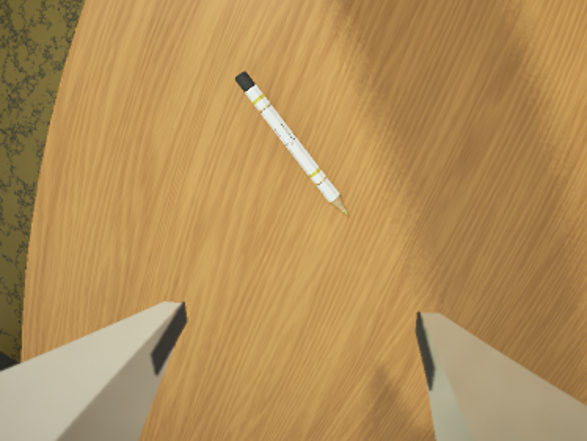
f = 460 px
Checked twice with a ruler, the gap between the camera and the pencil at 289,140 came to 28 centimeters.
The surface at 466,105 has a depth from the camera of 27 centimeters.
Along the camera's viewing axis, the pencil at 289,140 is 28 centimeters out.
